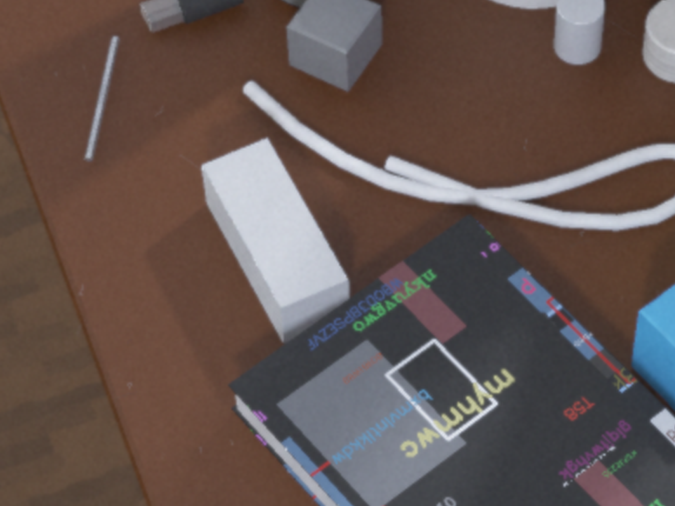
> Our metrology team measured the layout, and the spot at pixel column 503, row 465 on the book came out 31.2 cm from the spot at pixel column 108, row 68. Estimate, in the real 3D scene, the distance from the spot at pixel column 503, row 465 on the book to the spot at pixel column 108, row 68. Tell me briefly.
31.2 cm, as you mentioned.
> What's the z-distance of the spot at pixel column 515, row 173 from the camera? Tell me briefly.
It's 124.3 cm away.
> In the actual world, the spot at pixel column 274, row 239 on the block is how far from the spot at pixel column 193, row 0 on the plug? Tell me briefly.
16.8 cm
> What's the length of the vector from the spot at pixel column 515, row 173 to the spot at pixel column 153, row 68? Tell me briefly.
It comes to 19.7 cm.
